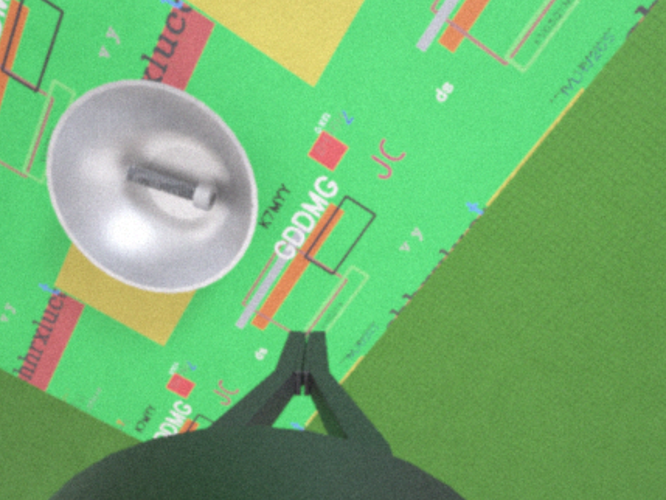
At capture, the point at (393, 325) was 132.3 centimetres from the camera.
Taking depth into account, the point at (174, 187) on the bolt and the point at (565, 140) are 118.9 centimetres apart.
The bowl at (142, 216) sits 26.2 centimetres from the camera.
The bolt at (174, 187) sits 24.2 centimetres from the camera.
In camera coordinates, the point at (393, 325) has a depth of 132.3 centimetres.
